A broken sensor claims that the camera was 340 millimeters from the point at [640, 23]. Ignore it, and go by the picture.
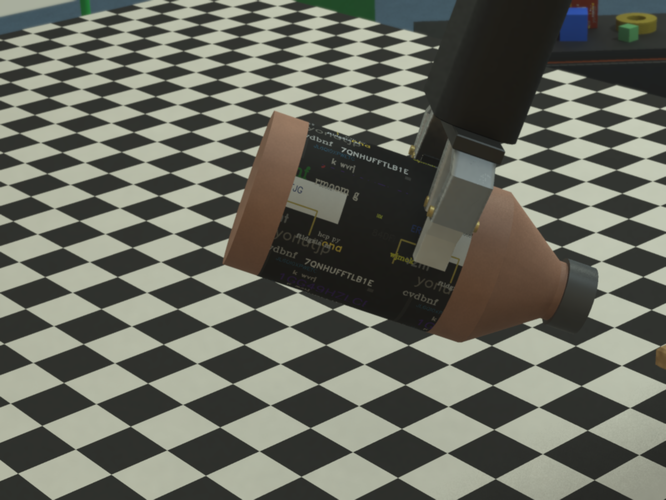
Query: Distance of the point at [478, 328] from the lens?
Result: ~633 millimeters
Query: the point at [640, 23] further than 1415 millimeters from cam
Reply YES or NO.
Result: YES
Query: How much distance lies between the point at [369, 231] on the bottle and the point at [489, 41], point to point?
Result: ~89 millimeters
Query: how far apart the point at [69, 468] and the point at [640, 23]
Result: ~1996 millimeters
